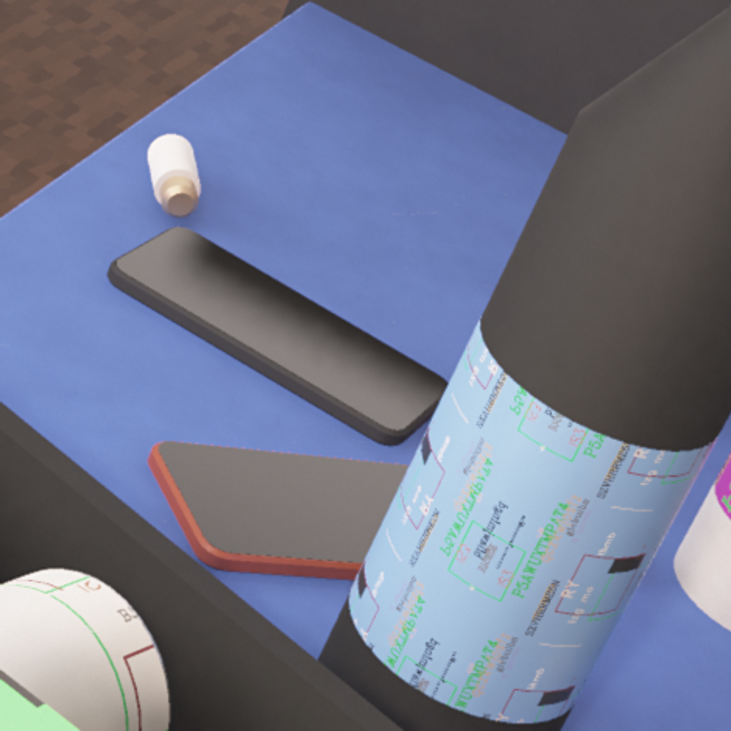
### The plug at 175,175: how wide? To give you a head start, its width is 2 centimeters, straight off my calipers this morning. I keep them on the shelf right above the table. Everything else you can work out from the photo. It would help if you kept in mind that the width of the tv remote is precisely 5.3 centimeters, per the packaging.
2 centimeters.

